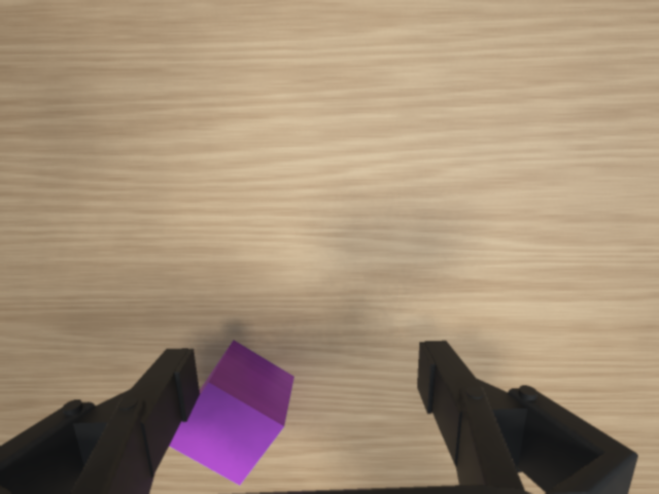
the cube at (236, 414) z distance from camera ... 0.15 m
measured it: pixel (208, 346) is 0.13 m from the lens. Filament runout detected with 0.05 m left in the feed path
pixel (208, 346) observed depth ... 0.13 m
